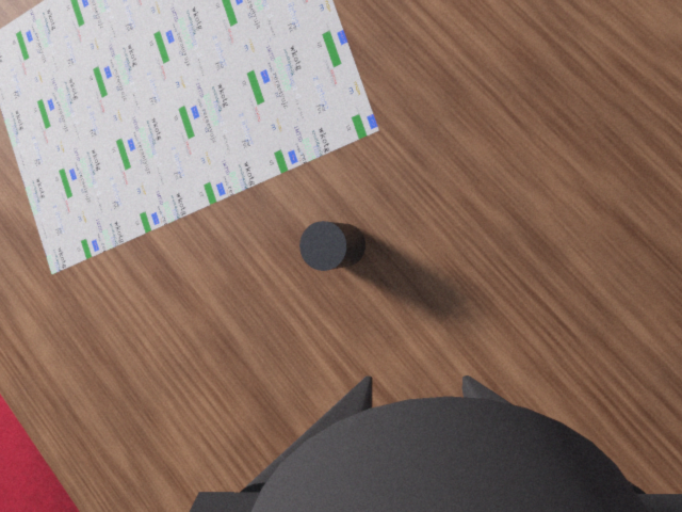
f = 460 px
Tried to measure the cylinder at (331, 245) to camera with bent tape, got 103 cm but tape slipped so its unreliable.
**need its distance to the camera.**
27.1 cm.

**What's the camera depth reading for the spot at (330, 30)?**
31.1 cm.

